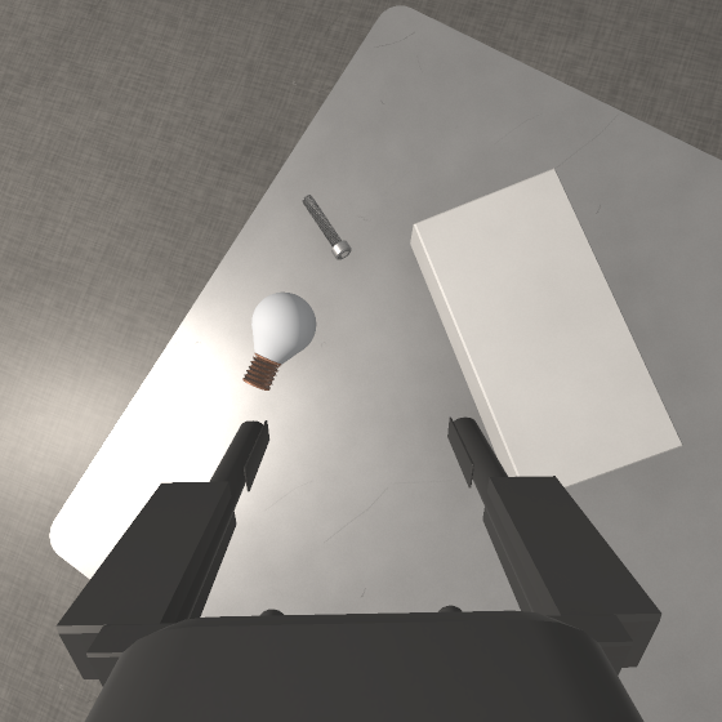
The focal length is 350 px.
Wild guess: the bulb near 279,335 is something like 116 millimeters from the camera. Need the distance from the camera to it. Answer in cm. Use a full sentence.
The camera depth at the bulb near 279,335 is 15 centimeters.
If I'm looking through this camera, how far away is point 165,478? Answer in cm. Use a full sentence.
Point 165,478 is at a depth of 17.6 centimeters.
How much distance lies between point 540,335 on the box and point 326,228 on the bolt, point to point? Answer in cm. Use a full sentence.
As the crow flies, point 540,335 on the box to point 326,228 on the bolt is 11.1 centimeters.
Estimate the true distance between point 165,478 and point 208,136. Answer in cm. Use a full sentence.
In the real scene, point 165,478 and point 208,136 are separated by 18.5 centimeters, point to point.
